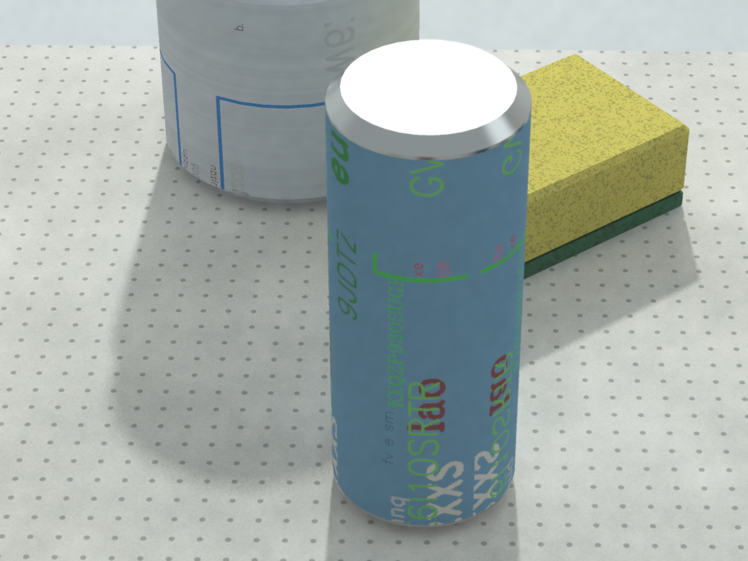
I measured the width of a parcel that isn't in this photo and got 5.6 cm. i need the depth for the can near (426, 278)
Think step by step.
Real size ≈ 5.2 cm
Endpoints: (328, 283), (523, 283)
Size in the image = 523 - 328 = 195 px
Focal length ≈ 2210 px
Distance = focal length · real size / size in the image = 2210 · 5.2 / 195 = 58.9 cm
